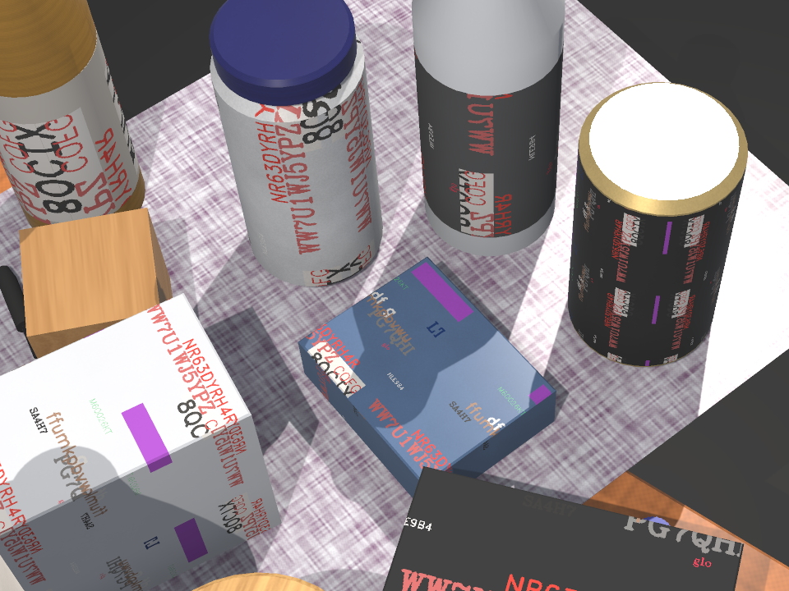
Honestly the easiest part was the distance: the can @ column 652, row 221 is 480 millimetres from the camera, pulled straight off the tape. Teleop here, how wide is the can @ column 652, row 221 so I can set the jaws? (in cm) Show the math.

Distance from the camera ≈ 48.0 cm (as stated)
Opposite edges: (574, 207), (729, 241)
Size in the image = sqrt((729 - 574)^2 + (241 - 207)^2) = 159 px
Focal length ≈ 1560 px
Real size = distance from the camera * size in the image / focal length = 48.0 * 159 / 1560 = 4.9 cm
